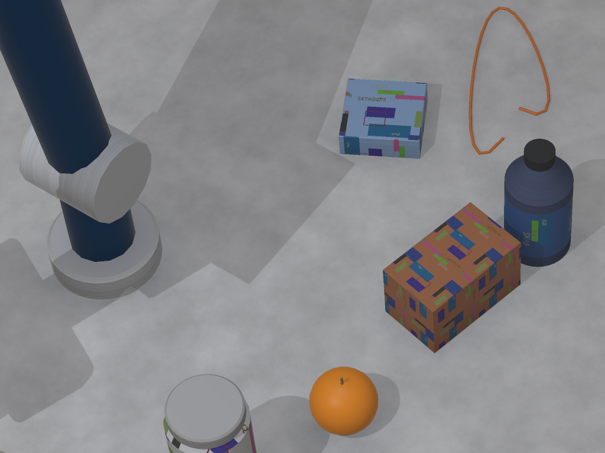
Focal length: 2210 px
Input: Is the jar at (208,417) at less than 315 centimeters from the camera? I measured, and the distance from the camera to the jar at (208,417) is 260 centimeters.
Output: Yep.
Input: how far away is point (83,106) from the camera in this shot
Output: About 268 centimeters.
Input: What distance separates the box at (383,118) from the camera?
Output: About 306 centimeters.
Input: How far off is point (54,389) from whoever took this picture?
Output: About 287 centimeters.
